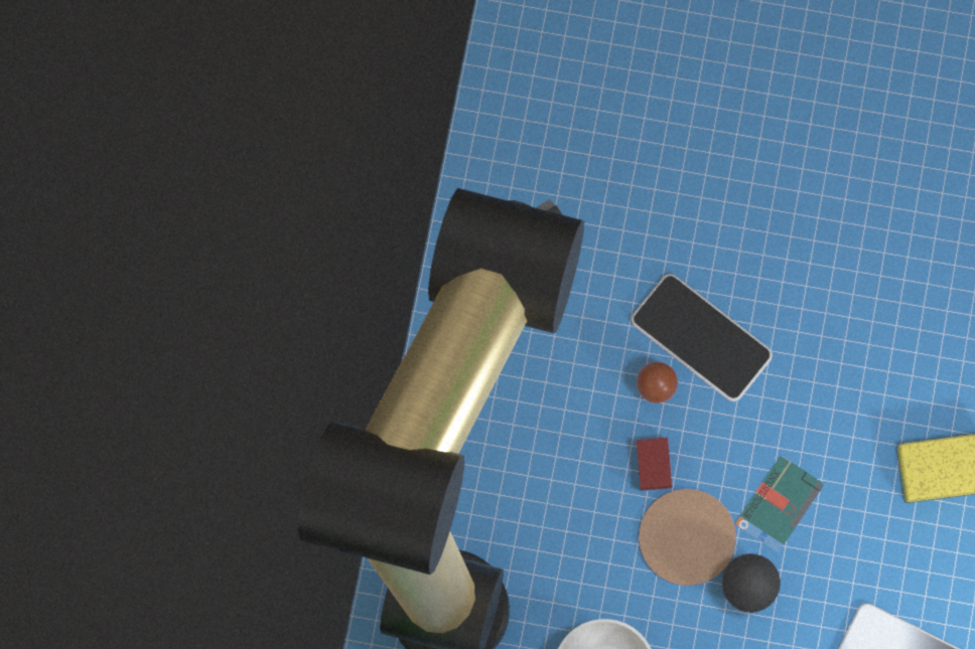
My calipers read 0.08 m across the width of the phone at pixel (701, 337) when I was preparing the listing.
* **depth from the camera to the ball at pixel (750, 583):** 2.64 m
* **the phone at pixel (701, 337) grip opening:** 0.08 m
